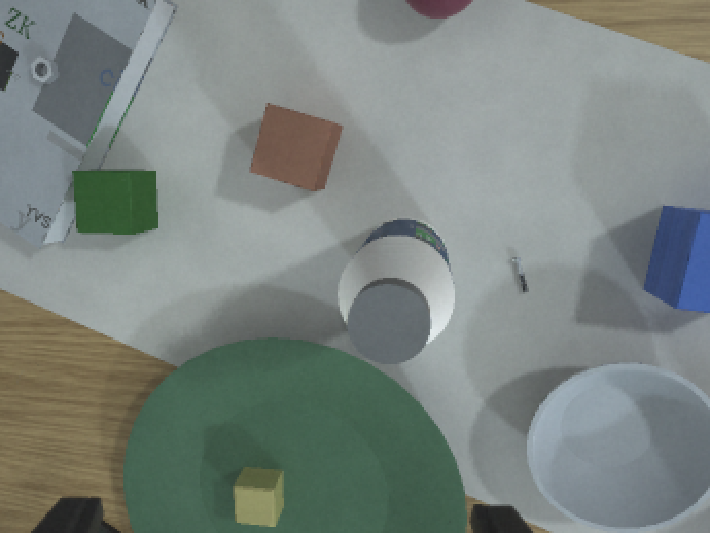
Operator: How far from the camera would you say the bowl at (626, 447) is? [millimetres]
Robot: 371 mm
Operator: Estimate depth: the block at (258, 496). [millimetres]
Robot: 375 mm
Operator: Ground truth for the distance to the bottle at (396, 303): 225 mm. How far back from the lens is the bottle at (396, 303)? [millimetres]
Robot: 225 mm
